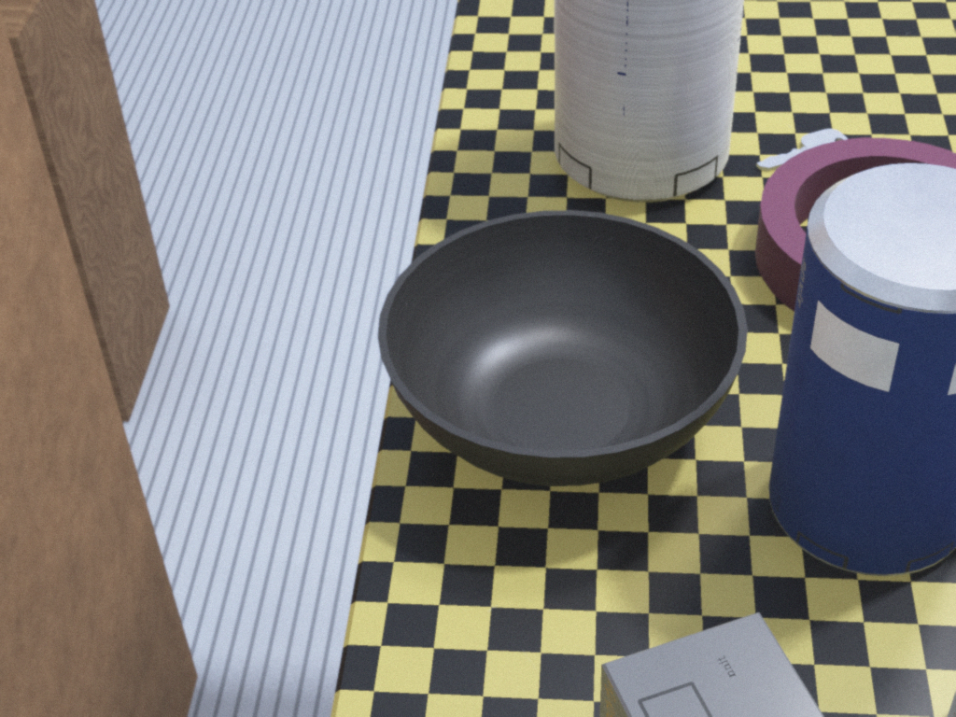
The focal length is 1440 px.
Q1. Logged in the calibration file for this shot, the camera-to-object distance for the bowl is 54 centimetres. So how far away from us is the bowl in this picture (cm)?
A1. 54 centimetres

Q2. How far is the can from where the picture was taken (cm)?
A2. 40.3 centimetres

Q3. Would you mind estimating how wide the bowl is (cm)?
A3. 12.2 centimetres

